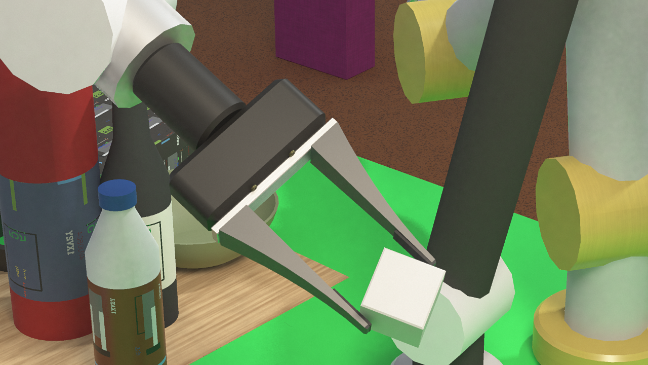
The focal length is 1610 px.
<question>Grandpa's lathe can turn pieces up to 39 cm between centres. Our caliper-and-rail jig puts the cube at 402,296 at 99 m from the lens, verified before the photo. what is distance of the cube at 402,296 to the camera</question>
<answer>That 99 m doesn't fit this picture. I'd estimate 99 cm.</answer>
